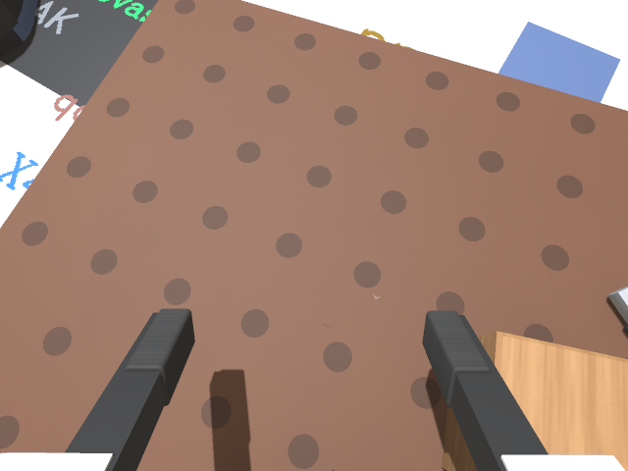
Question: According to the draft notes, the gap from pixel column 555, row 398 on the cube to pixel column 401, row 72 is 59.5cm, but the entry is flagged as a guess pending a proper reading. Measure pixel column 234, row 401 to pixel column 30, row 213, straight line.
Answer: About 11.6cm

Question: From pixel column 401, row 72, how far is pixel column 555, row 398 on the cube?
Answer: About 14.8cm

